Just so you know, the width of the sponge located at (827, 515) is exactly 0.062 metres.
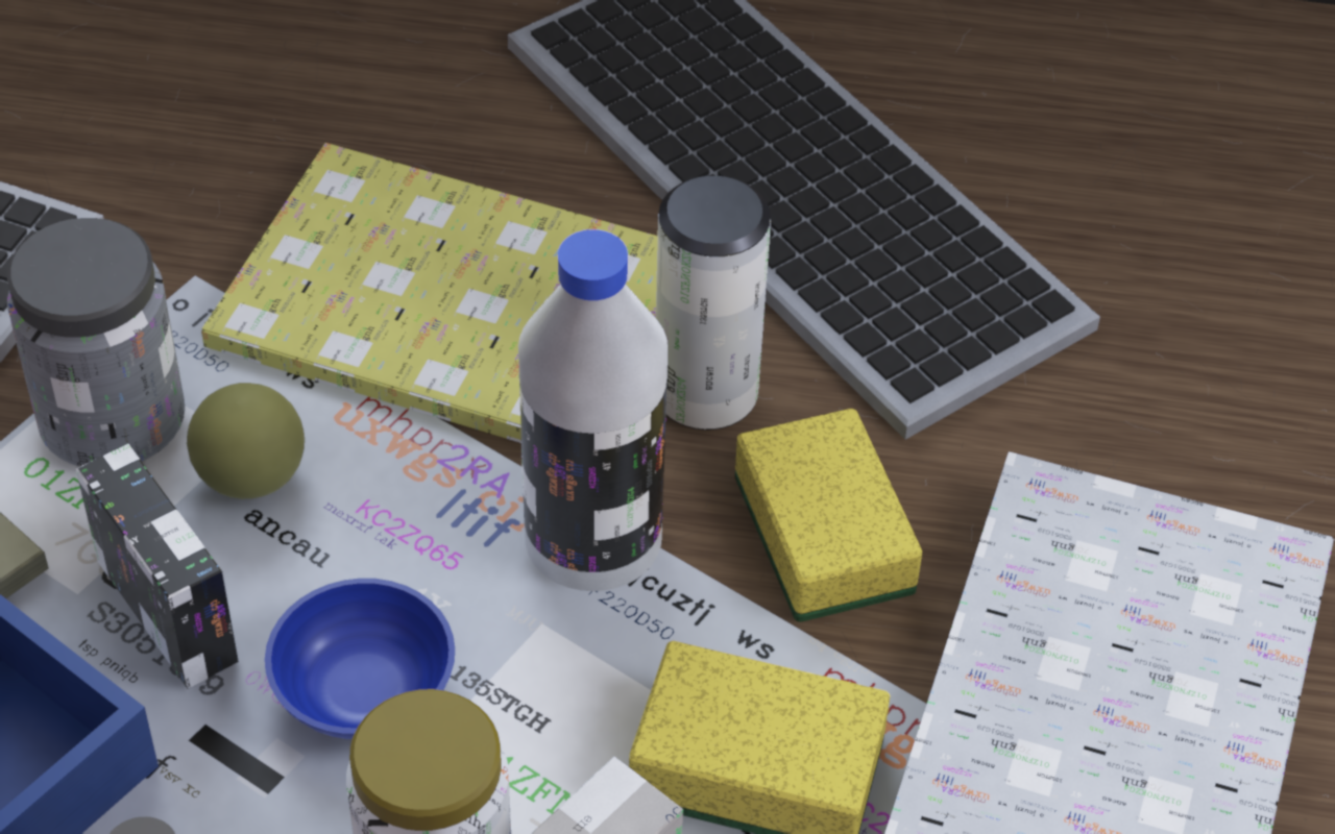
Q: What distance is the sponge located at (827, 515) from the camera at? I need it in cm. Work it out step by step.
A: Actual span ≈ 6.2 cm (as stated)
Edges: (761, 541), (891, 487)
Span in pixels = √((891 − 761)² + (541 − 487)²) = 141 px
Focal length ≈ 2610 px
Depth = focal length × actual span / span in pixels = 2610 × 6.2 / 141 = 114.8 cm
